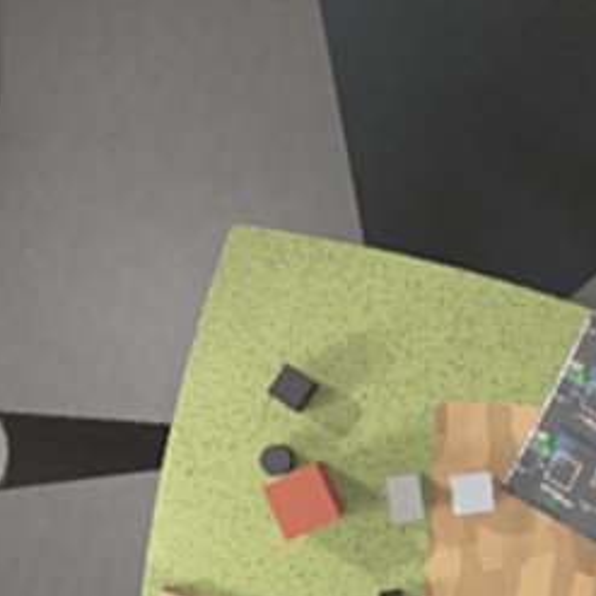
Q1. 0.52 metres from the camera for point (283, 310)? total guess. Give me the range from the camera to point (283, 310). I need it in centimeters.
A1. The depth at point (283, 310) is 43.6 cm.

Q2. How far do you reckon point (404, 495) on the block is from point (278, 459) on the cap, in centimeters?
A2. The straight-line distance between point (404, 495) on the block and point (278, 459) on the cap is 10.6 cm.

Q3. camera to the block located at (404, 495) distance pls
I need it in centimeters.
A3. The z-distance from the camera to the block located at (404, 495) is 33.8 cm.

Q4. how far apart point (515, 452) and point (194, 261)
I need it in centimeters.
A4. A straight line from point (515, 452) to point (194, 261) would be 122.3 cm long.

